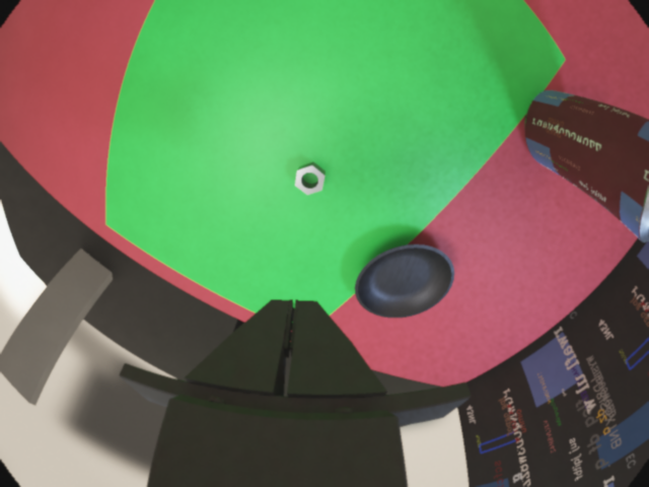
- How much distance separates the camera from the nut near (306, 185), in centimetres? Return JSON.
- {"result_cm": 17}
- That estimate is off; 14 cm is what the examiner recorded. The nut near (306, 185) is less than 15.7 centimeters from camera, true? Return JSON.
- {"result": true}
